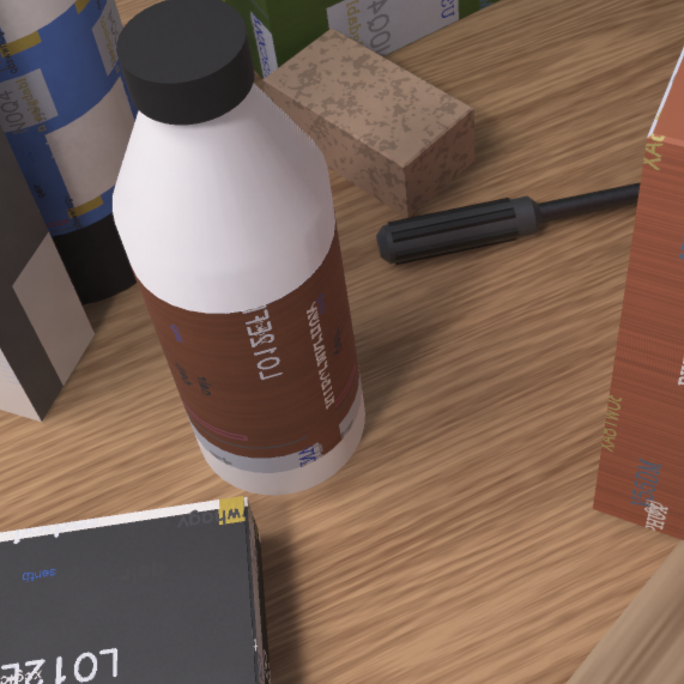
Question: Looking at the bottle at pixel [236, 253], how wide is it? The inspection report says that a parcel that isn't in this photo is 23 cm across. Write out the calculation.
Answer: Distance from the camera: about 30.7 cm
Edge pixels: (136, 281), (333, 209)
Apparent size = sqrt((333 - 136)^2 + (281 - 209)^2) = 210 px
Focal length: about 1180 px
Physical size = distance from the camera * apparent size / focal length = 30.7 * 210 / 1180 = 5.5 cm
